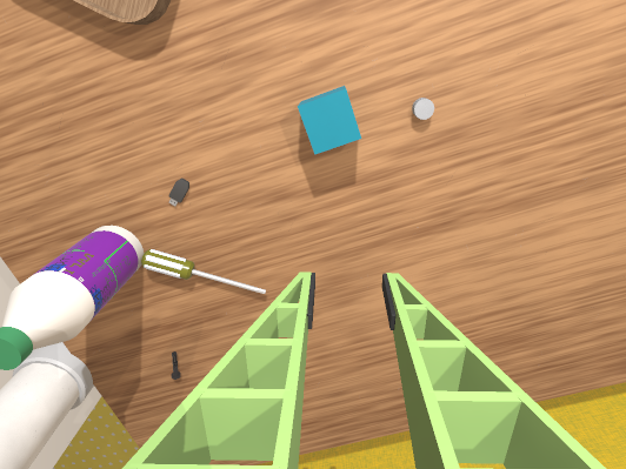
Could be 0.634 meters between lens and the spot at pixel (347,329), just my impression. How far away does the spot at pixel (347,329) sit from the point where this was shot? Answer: 0.493 meters
